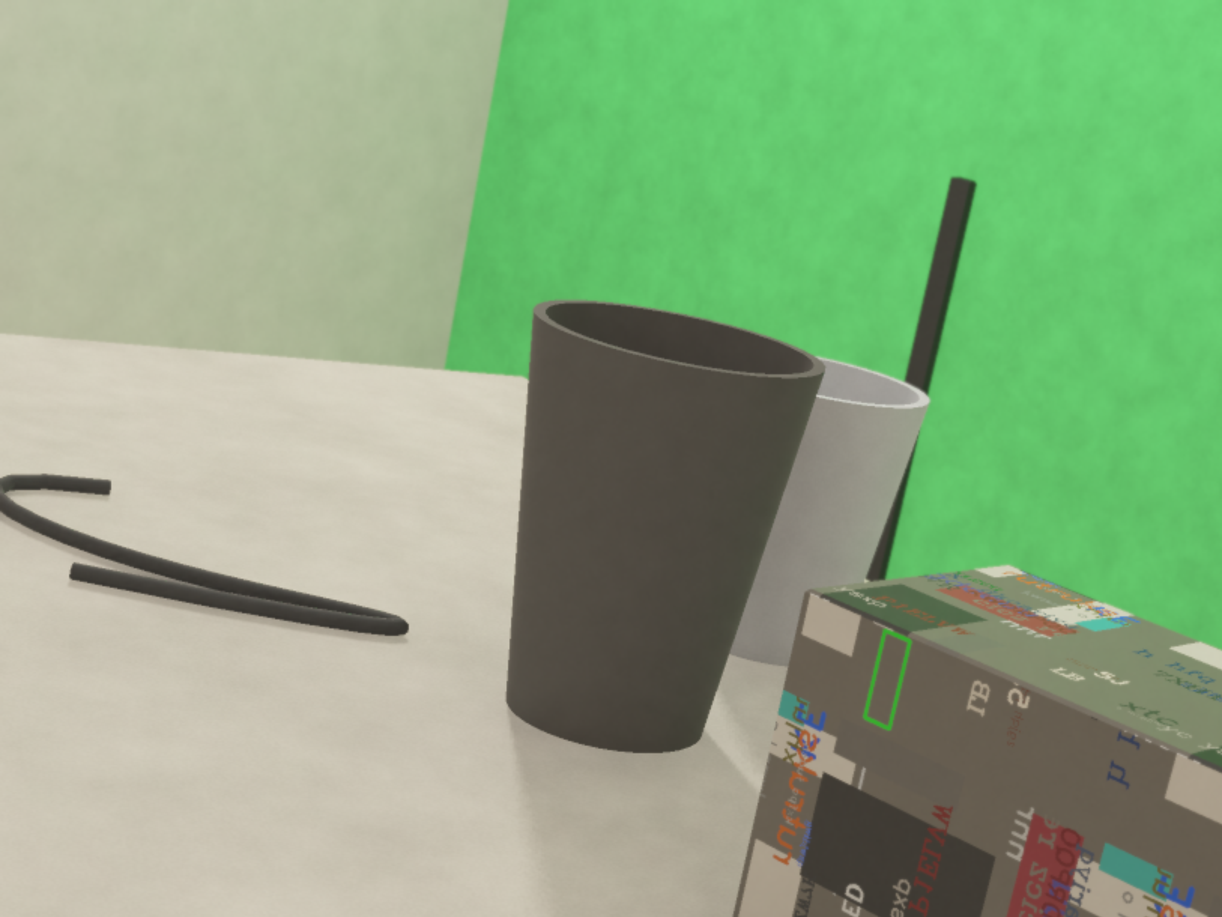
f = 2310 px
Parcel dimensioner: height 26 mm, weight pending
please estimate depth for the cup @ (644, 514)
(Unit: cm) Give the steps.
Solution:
Physical size ≈ 6.1 cm
Edges: (519, 506), (760, 555)
Apparent size = √((760 − 519)² + (555 − 506)²) = 246 px
Distance = focal length × physical size / apparent size = 2310 × 6.1 / 246 = 57.3 cm
